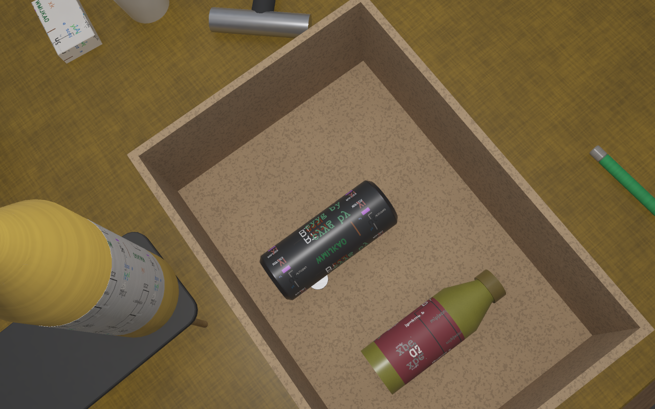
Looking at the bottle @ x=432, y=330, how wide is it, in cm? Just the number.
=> 4.7
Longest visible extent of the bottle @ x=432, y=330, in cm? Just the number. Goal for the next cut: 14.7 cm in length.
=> 14.1
